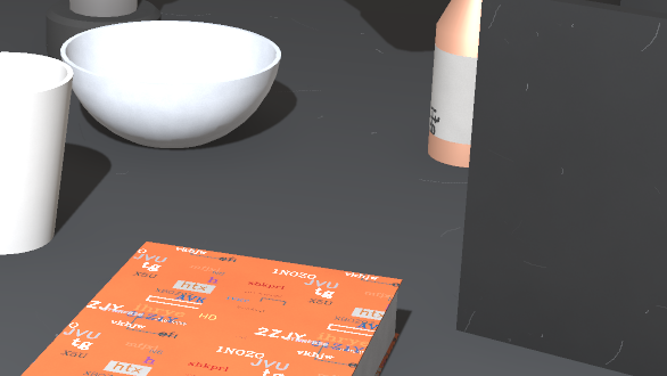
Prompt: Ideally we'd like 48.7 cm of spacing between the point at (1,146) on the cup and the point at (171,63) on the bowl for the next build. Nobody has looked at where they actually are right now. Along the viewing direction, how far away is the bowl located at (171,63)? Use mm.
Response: 1090 millimetres.

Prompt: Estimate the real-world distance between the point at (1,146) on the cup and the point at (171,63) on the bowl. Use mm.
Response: 273 millimetres.

